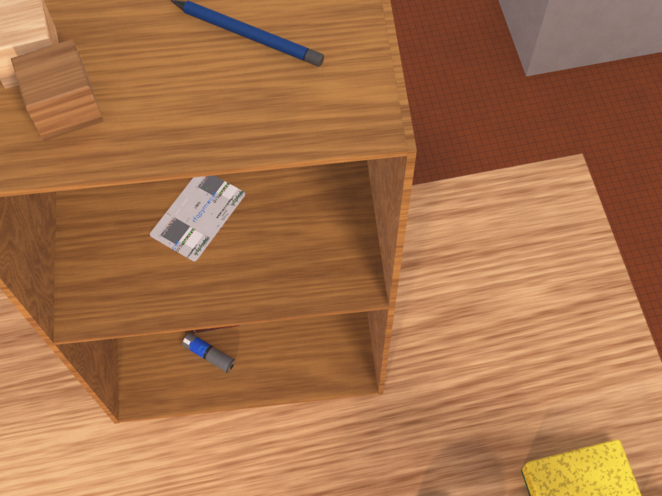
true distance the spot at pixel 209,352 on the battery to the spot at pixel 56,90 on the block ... 563 millimeters
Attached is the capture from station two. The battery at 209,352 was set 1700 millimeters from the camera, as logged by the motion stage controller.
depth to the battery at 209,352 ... 1700 millimeters
